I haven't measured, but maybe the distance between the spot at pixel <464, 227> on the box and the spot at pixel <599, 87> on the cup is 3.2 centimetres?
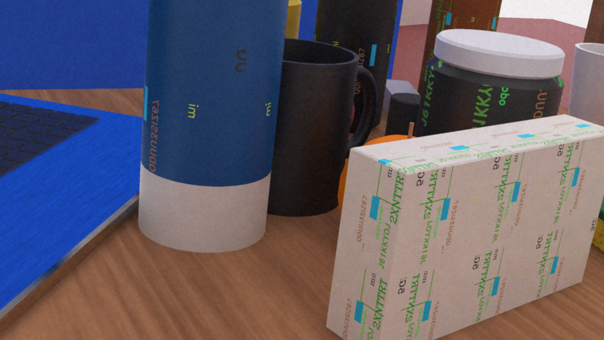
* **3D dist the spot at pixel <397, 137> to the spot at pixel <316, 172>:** 6.4 centimetres
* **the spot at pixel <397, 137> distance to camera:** 46.5 centimetres
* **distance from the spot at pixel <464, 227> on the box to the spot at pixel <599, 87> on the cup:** 37.2 centimetres
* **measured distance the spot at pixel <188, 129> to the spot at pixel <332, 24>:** 27.5 centimetres
